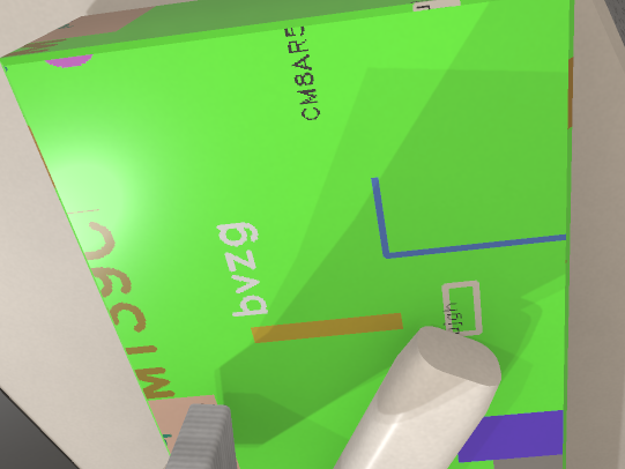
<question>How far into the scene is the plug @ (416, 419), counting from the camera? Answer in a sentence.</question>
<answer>Measured from the camera, the plug @ (416, 419) is 9.3 centimeters away.</answer>
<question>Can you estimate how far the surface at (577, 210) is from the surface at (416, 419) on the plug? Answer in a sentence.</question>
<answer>Measured in 3D, the distance from the surface at (416, 419) on the plug to the surface at (577, 210) is 5.1 centimeters.</answer>
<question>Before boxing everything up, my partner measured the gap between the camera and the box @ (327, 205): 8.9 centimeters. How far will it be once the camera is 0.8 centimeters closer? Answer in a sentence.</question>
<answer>That comes to 8.1 centimeters.</answer>
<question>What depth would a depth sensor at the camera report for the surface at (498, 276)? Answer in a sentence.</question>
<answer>Along the camera's viewing axis, the surface at (498, 276) is 9.2 centimeters out.</answer>
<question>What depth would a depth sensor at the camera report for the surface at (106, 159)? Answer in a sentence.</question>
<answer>The surface at (106, 159) is at a depth of 8.9 centimeters.</answer>
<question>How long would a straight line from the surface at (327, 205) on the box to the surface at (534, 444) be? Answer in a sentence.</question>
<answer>The 3D distance between the surface at (327, 205) on the box and the surface at (534, 444) comes to 5.9 centimeters.</answer>
